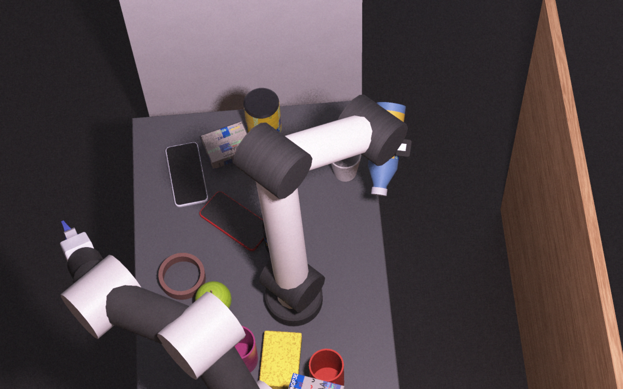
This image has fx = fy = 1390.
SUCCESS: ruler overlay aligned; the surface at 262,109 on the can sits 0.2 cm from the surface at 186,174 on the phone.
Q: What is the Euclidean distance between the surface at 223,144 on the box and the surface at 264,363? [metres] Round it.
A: 0.5 metres.
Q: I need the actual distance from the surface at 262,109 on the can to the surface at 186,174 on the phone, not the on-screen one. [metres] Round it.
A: It looks closer to 0.2 metres, so I'd double-check that 0.2 cm.
